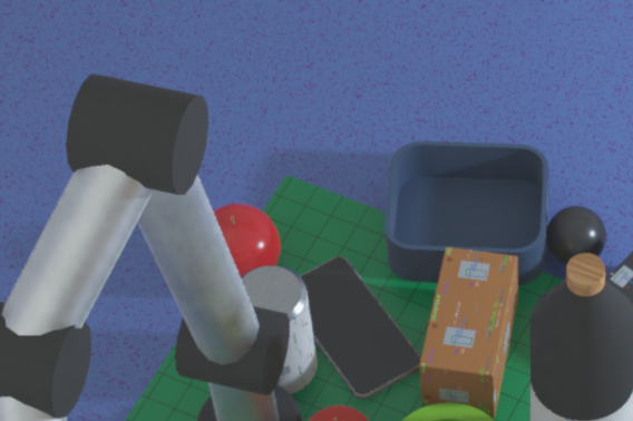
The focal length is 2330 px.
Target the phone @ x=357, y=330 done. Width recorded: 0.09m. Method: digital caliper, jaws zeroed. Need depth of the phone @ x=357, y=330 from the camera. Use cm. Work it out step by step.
Real size ≈ 9.0 cm (your figure)
Edges: (321, 351), (381, 306)
Size in the image = √((381 − 321)² + (351 − 306)²) = 75 px
Depth = focal length × real size ÷ size in the image = 2330 × 9.0 ÷ 75 = 279.6 cm
